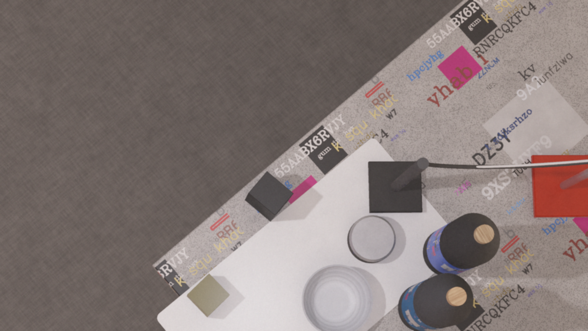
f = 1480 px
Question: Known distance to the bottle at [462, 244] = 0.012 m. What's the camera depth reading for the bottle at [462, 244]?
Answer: That 0.012 m doesn't fit this picture. I'd estimate 2.44 m.

